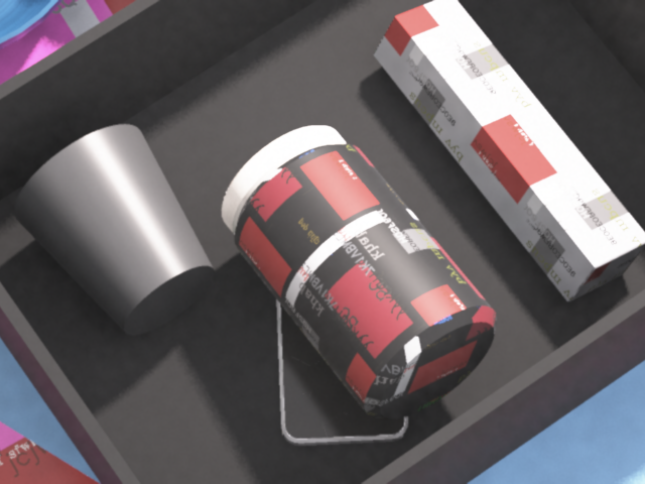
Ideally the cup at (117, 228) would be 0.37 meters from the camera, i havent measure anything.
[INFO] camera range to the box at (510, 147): 1.34 meters
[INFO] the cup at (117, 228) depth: 1.3 meters
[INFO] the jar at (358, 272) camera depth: 1.26 meters
